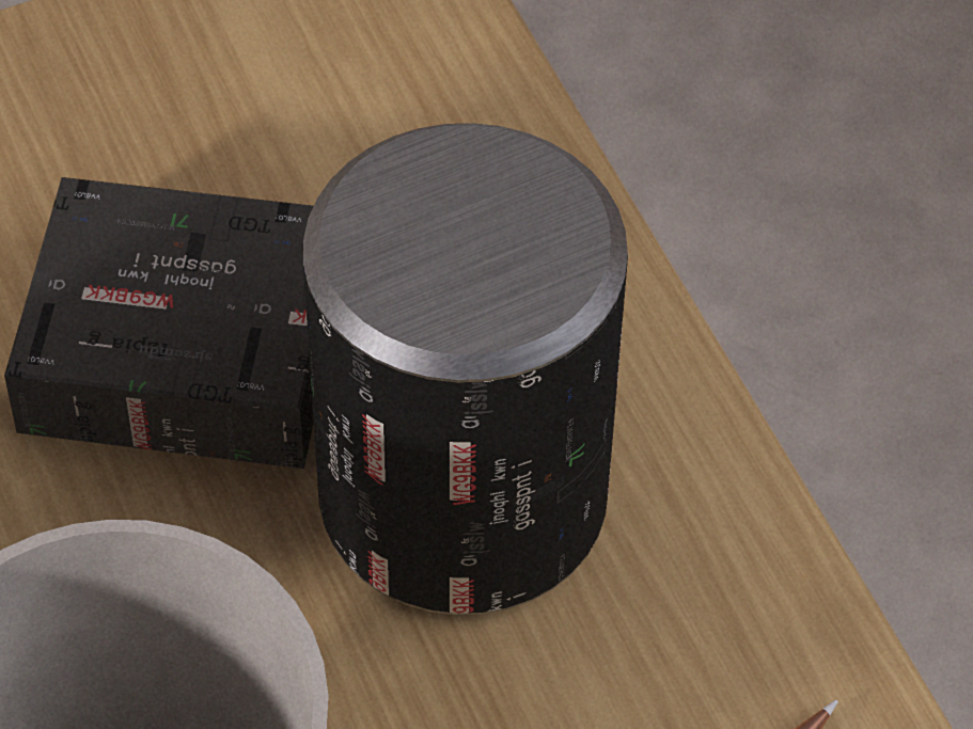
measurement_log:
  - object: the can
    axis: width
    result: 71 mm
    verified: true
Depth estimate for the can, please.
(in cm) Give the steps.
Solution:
Physical size ≈ 7.1 cm (your figure)
Endpoints: (310, 368), (617, 368)
Size in the image = 617 - 310 = 307 px
Focal length ≈ 2880 px
Depth = focal length * physical size / size in the image = 2880 * 7.1 / 307 = 66.6 cm
